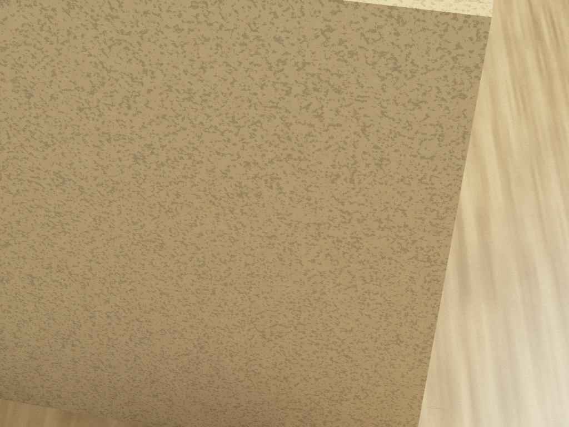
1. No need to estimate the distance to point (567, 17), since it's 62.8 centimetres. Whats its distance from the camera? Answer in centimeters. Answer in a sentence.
The camera depth at point (567, 17) is 62.8 centimetres.
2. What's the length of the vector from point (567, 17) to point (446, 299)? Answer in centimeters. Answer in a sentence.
Measured in 3D, the distance from point (567, 17) to point (446, 299) is 24.6 centimetres.
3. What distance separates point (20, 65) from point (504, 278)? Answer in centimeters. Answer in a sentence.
As the crow flies, point (20, 65) to point (504, 278) is 28.9 centimetres.
